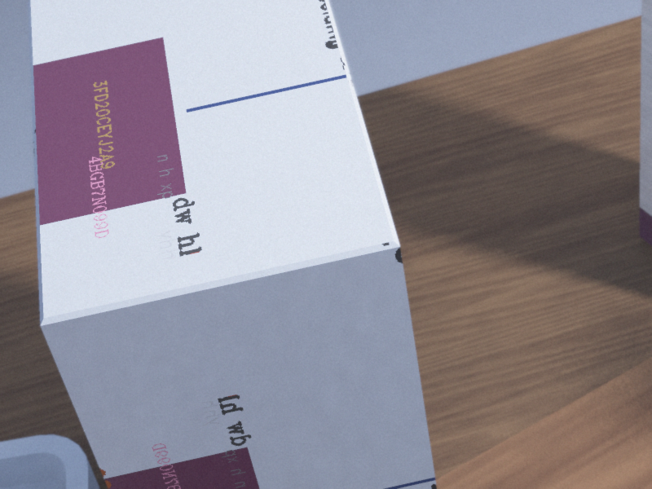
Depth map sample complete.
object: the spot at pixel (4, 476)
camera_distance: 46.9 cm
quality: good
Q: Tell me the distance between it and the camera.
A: 46.9 cm.
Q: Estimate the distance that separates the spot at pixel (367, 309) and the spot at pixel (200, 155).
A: 4.2 cm.
